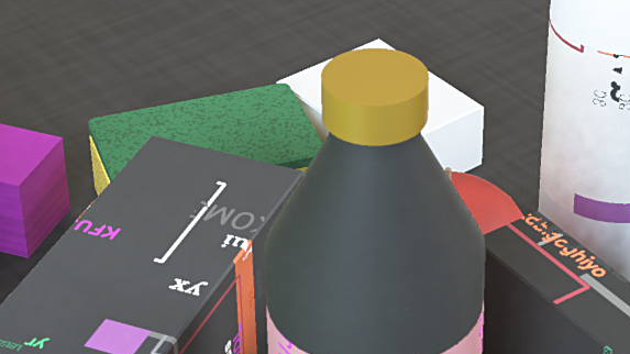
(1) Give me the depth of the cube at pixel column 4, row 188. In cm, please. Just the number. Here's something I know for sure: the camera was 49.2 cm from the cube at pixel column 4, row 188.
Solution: 49.2
